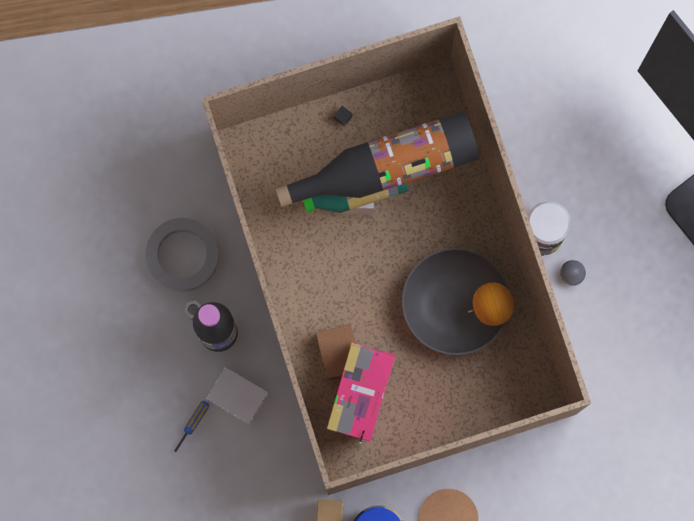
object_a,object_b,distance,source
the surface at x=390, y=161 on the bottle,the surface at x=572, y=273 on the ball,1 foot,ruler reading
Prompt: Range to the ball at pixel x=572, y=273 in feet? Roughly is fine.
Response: 10

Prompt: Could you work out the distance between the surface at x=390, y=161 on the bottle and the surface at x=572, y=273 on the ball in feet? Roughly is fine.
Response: 1

